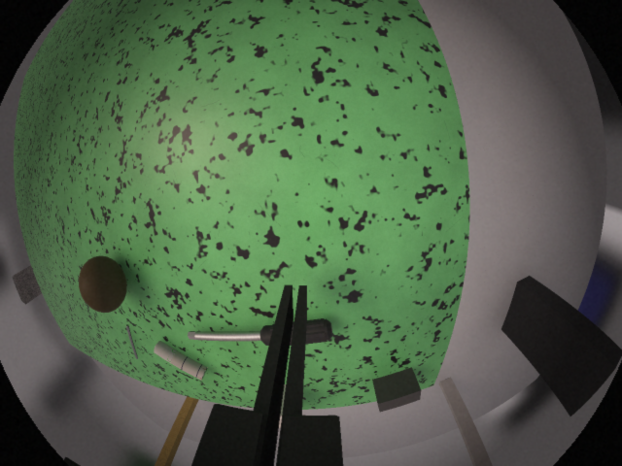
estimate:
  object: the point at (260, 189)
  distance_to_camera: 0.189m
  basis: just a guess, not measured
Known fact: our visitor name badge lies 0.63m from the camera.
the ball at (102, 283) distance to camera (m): 0.114
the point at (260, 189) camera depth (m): 0.129
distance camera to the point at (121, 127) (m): 0.114
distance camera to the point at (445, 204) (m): 0.128
